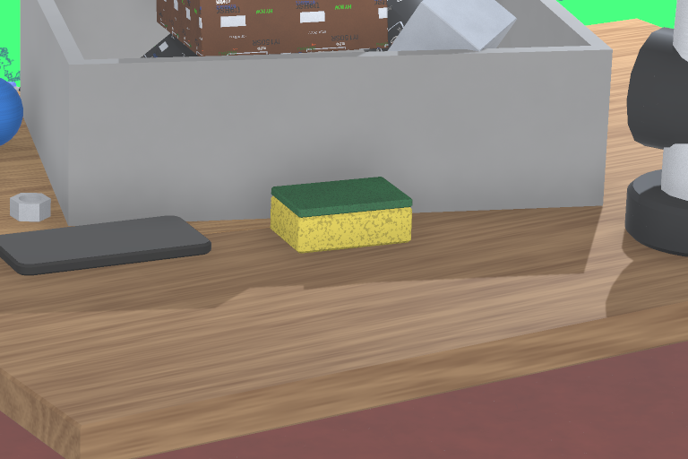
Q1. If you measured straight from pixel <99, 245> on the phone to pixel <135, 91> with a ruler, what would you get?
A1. That's roughly 0.12 meters.

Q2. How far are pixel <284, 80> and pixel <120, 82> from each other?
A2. approx 0.12 meters

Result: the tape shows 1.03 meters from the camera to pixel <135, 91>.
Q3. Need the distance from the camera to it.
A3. It's 1.03 meters.

